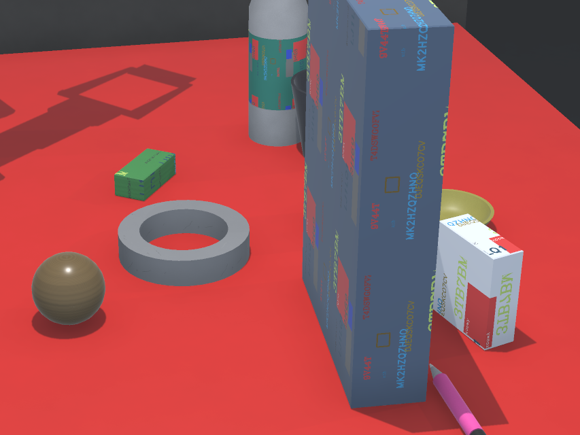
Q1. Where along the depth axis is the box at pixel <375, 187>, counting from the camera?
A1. about 32.7 inches

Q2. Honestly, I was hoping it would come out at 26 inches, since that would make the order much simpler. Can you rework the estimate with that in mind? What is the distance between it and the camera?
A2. about 32.7 inches

